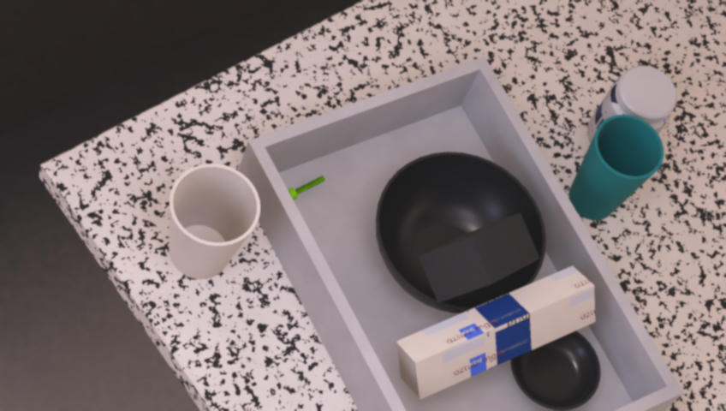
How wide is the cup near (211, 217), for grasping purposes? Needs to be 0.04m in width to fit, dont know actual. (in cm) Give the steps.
Depth ≈ 167.9 cm
Endpoints: (169, 221), (257, 221)
Span in pixels = 257 − 169 = 88 px
Focal length ≈ 1890 px
Physical span = depth × span in pixels ÷ focal length = 167.9 × 88 ÷ 1890 = 7.8 cm
